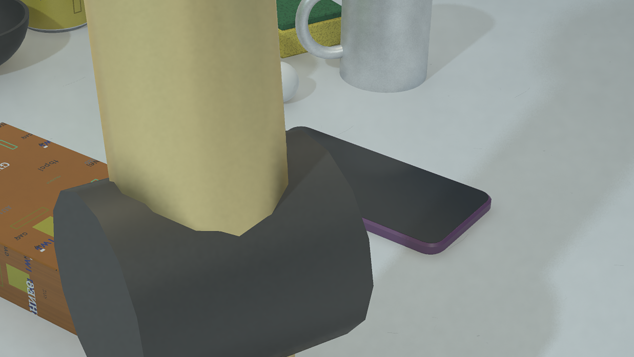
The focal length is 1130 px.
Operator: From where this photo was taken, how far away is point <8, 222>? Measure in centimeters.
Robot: 63 cm.
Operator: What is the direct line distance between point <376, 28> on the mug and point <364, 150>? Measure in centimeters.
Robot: 12 cm.
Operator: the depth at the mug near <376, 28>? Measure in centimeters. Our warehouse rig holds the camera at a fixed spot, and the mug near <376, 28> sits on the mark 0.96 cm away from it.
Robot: That 0.96 cm doesn't fit this picture. I'd estimate 84 cm.
